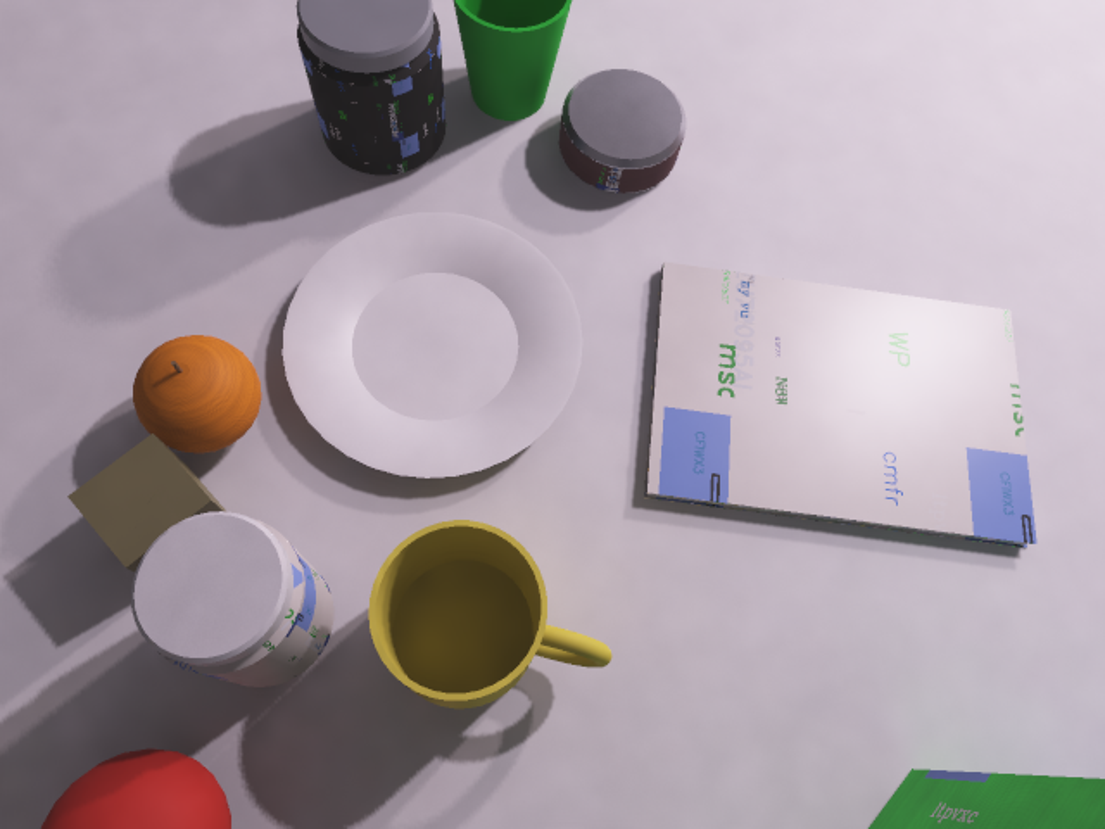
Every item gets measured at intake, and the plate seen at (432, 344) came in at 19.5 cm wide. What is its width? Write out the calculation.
True size = 19.5 cm (from the question)
No estimate is needed, so the answer is 19.5 cm.
